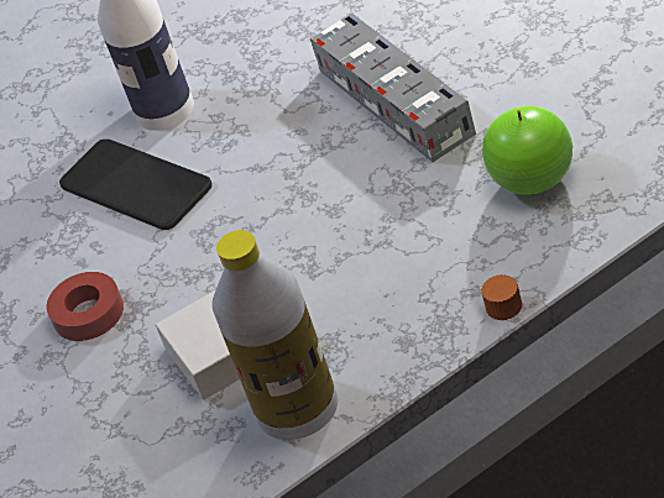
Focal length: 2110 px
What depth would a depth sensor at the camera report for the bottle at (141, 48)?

1.92 meters.

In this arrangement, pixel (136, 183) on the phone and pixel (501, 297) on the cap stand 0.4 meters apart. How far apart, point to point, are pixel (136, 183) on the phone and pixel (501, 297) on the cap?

0.4 meters.

